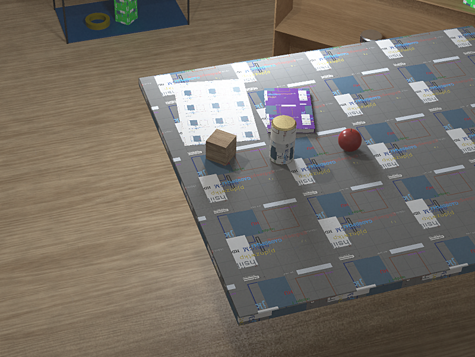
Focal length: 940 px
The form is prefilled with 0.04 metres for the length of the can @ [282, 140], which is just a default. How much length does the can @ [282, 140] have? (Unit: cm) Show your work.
Distance ≈ 248.9 cm
Edge pixels: (280, 164), (284, 115)
Size in the image = √((284 - 280)² + (164 - 115)²) = 49 px
Physical size = distance · size in the image / focal length = 248.9 · 49 / 940 = 13.0 cm
